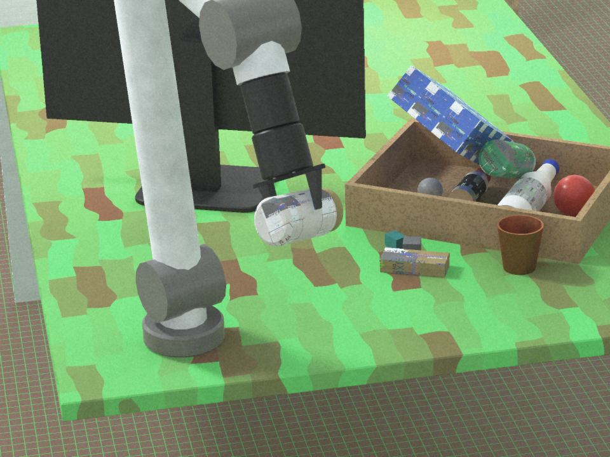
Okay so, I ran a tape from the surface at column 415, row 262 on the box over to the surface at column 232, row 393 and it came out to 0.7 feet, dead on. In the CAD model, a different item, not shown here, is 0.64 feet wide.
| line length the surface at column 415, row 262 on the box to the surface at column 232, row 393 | 0.7 feet. |
